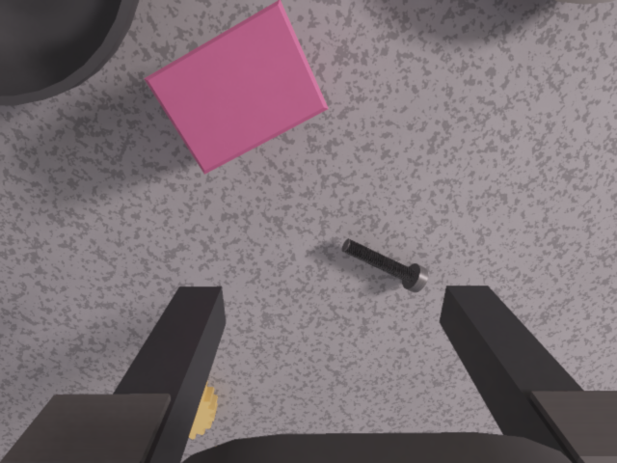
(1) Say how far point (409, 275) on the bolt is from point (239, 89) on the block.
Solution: about 12.6 centimeters
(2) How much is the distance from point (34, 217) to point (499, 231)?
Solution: about 24.2 centimeters
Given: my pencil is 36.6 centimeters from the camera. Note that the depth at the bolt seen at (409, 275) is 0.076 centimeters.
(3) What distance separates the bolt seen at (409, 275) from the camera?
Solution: About 17.9 centimeters, going by the photo. Is 0.076 centimeters a typo?
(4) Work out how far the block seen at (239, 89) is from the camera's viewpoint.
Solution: about 10.4 centimeters
